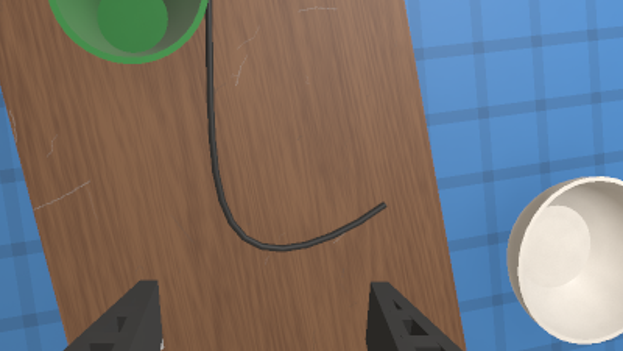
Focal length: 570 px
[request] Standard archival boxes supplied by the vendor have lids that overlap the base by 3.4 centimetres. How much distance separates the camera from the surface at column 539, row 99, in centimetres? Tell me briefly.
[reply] The surface at column 539, row 99 has a depth from the camera of 43.8 centimetres.
